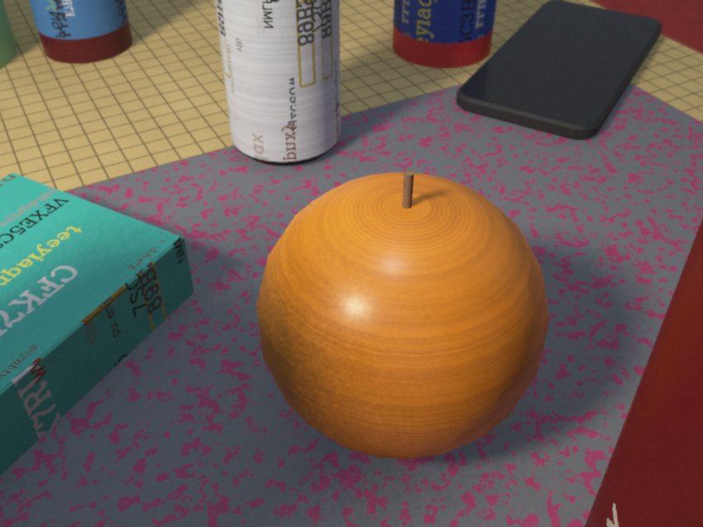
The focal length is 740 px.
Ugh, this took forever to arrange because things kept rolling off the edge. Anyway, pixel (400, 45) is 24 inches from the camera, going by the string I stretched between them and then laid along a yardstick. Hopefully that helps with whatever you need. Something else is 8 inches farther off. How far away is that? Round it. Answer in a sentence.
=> Going by the figure you gave, it's 32 inches.
